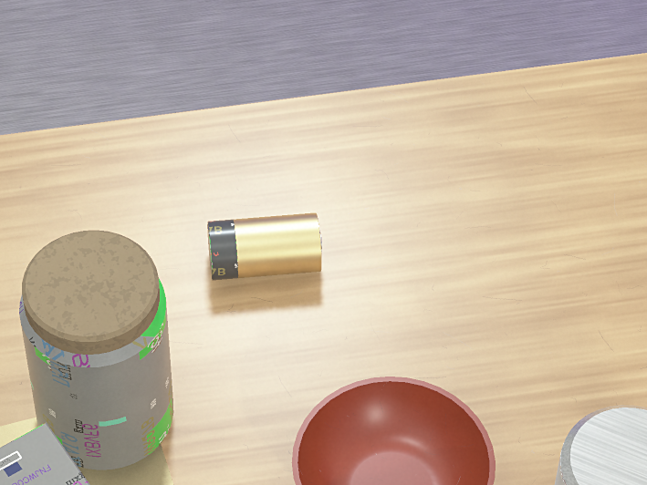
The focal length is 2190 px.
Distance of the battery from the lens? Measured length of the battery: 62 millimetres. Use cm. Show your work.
True size = 6.2 cm (your figure)
Edge pixels: (209, 250), (321, 241)
Size in pixels = √((321 - 209)² + (250 - 241)²) = 112 px
Depth = focal length · true size / size in pixels = 2190 · 6.2 / 112 = 121.2 cm
